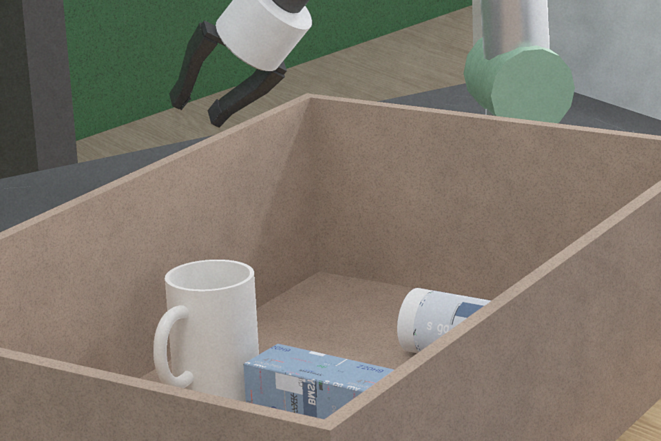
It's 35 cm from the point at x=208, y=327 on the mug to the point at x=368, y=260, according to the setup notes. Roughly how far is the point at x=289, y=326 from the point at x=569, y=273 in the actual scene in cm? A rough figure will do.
47 cm
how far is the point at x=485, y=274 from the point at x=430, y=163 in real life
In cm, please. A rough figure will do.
13 cm
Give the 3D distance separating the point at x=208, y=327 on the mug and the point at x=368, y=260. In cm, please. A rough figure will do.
35 cm
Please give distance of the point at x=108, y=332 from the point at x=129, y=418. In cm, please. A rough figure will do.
45 cm
